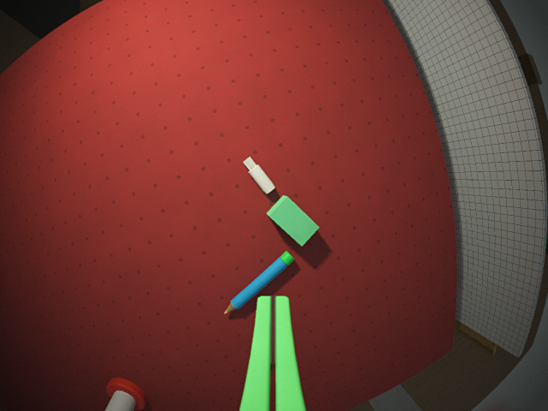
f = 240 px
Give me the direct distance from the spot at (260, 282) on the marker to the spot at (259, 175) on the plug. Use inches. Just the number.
5.8
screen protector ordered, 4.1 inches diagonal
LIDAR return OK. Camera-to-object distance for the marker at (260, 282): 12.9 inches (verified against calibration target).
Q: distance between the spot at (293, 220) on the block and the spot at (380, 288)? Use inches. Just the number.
8.5
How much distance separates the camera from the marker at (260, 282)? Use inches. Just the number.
12.9
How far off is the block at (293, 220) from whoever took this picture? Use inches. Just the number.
12.3
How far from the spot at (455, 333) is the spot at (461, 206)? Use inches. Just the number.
82.7
